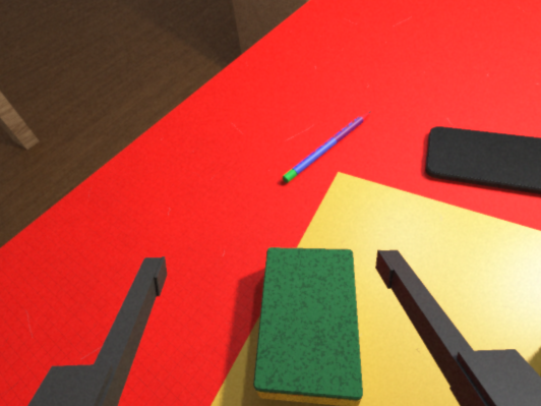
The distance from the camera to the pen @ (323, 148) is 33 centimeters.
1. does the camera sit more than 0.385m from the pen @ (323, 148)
no
